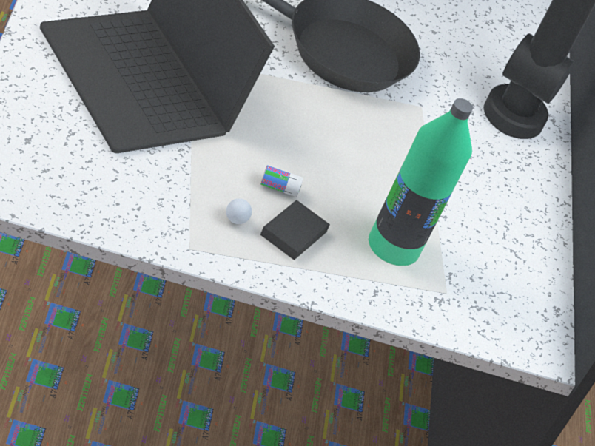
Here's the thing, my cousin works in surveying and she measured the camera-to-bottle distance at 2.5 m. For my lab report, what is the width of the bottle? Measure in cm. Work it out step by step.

Depth = 250.0 cm (as stated)
Endpoints: (400, 168), (451, 193)
Size in pixels = √((451 − 400)² + (193 − 168)²) = 57 px
Focal length ≈ 1590 px
True size = depth × size in pixels / focal length = 250.0 × 57 / 1590 = 9.0 cm
